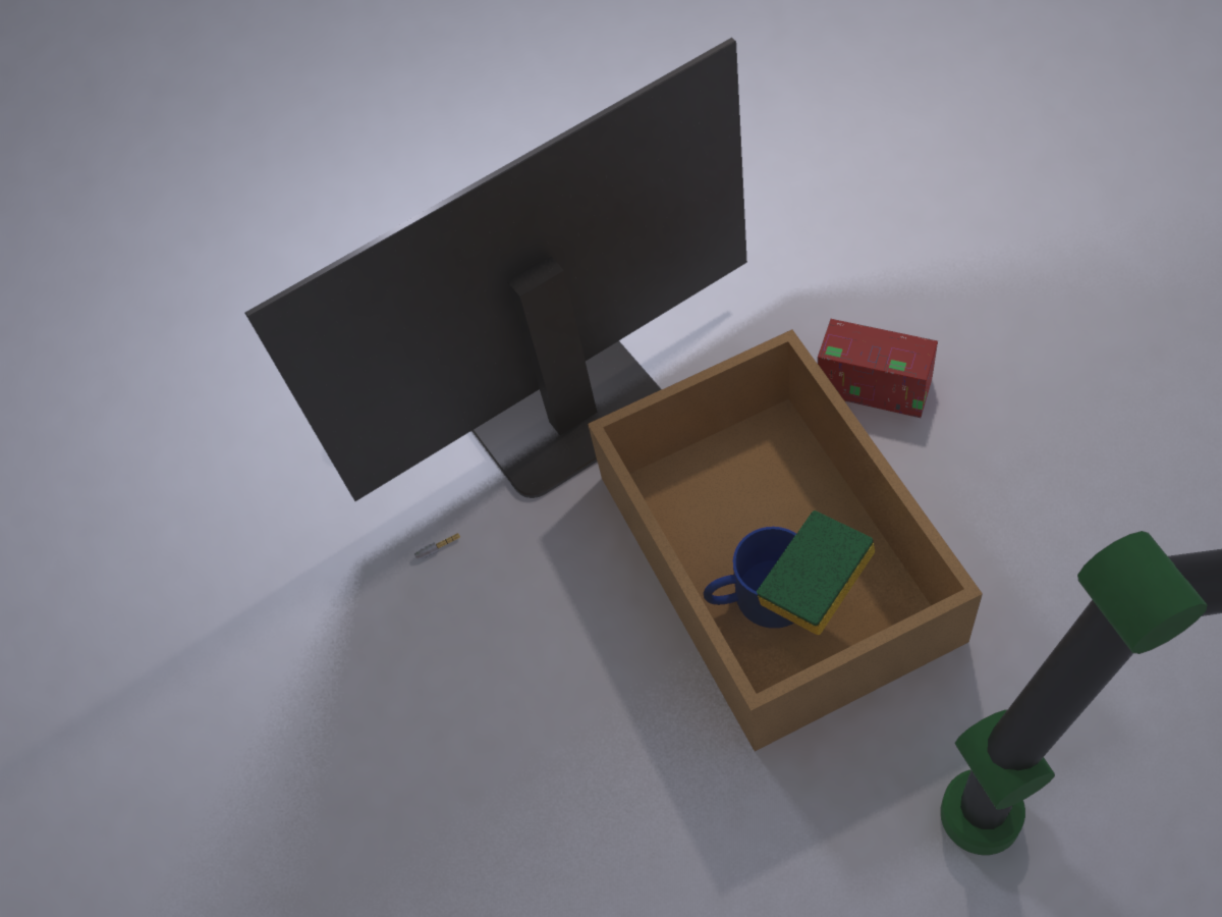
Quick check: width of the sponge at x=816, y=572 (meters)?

0.08

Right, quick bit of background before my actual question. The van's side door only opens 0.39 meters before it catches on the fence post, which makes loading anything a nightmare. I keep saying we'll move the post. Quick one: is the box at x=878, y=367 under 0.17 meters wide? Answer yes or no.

Yes

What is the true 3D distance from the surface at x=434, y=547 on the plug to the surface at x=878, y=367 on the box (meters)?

0.56

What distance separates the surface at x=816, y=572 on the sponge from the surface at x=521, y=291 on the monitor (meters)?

0.42

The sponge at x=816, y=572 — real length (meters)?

0.12

